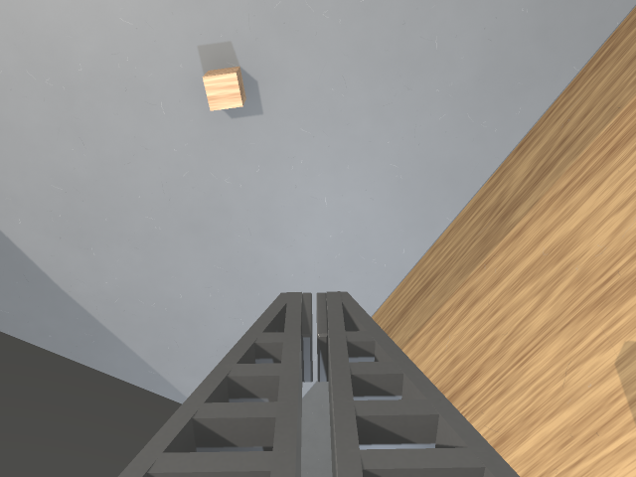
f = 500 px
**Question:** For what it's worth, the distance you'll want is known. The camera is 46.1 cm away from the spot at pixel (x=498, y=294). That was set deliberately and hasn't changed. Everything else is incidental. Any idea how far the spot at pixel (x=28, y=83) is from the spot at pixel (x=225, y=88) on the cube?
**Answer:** 12.3 cm

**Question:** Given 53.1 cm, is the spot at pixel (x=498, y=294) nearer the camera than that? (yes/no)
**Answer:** yes

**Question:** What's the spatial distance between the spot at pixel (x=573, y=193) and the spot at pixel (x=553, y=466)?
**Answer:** 22.9 cm

